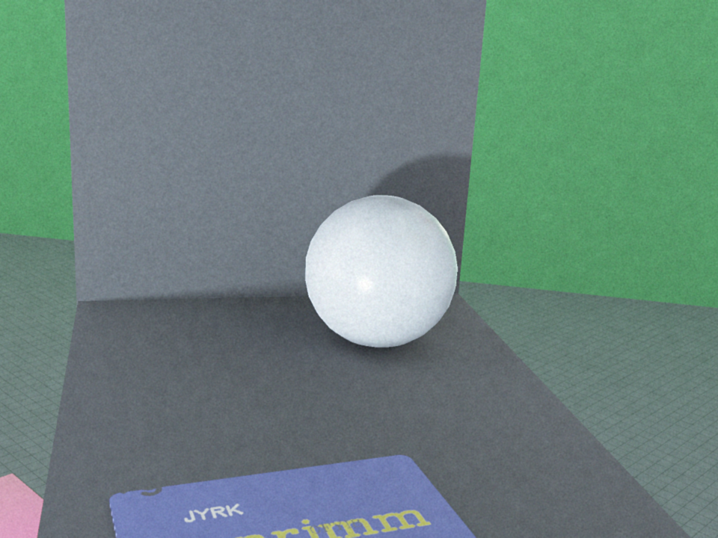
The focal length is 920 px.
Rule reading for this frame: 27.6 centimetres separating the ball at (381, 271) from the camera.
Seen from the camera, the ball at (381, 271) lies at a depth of 27.6 centimetres.
